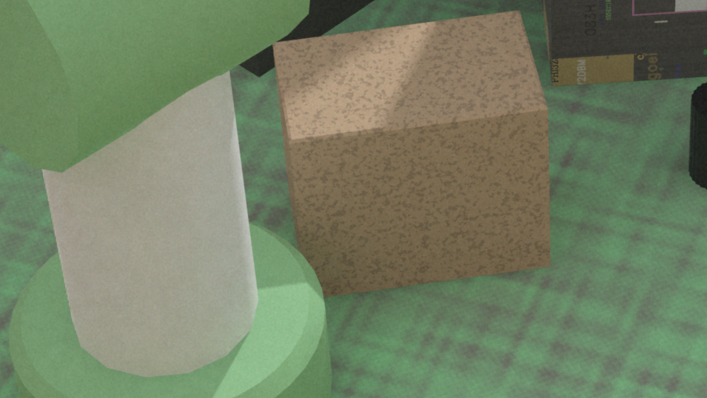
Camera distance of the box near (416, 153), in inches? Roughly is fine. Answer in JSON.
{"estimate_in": 28}
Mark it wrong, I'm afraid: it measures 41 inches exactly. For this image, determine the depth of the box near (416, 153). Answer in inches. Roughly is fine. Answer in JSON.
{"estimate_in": 41}
